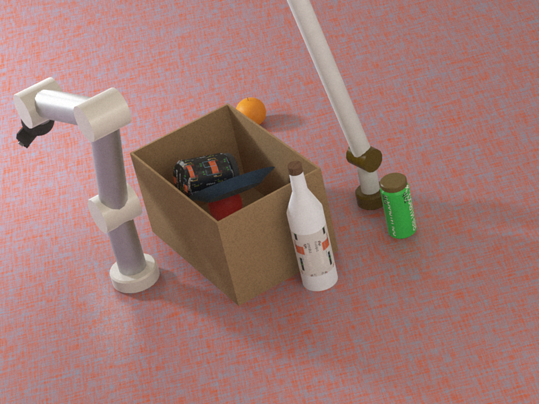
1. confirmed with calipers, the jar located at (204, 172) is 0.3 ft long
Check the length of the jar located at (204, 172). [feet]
0.3 ft
